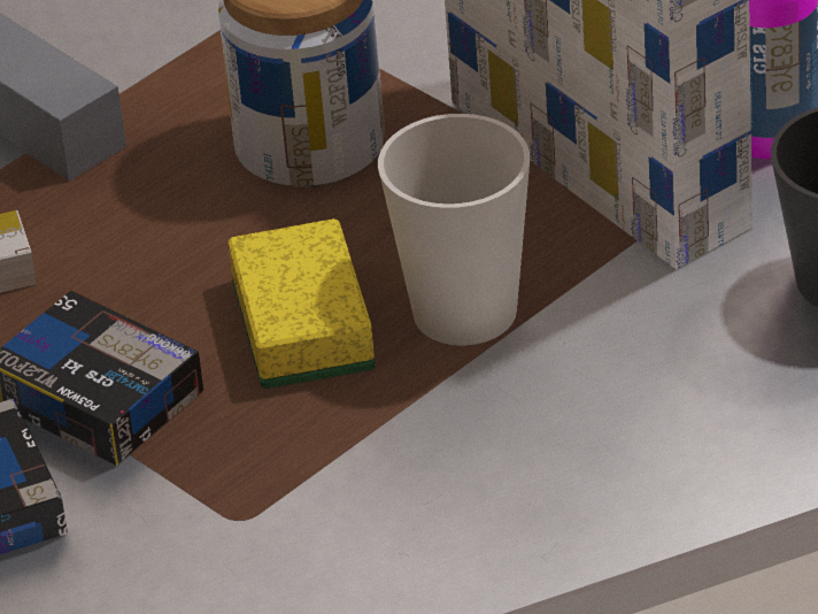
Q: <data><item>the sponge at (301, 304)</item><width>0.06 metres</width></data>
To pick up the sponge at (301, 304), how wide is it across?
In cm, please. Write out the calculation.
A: True size ≈ 6.0 cm, as given
Answer: 6.0 cm
